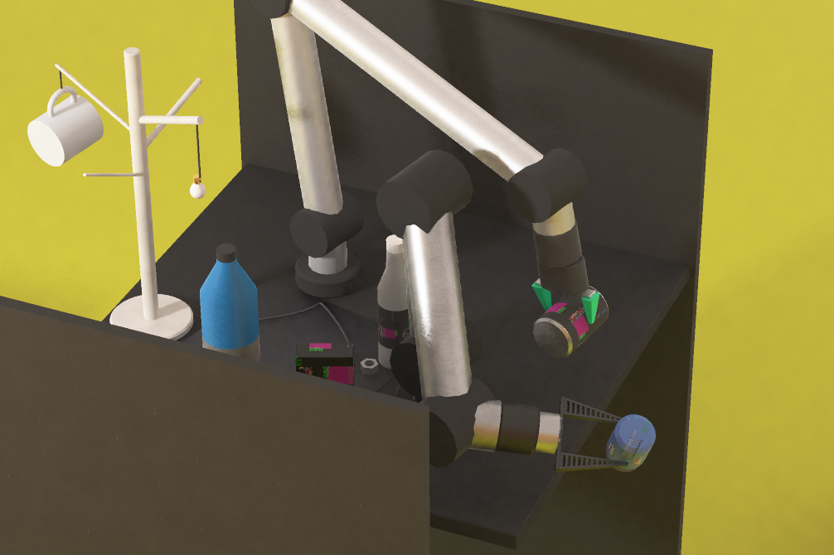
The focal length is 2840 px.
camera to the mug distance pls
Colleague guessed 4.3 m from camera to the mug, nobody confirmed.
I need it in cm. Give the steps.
Physical size ≈ 11.7 cm
Edge pixels: (32, 145), (92, 105)
Size in the image = √((92 − 32)² + (145 − 105)²) = 72 px
Depth = focal length × physical size / size in the image = 2840 × 11.7 / 72 = 461.5 cm
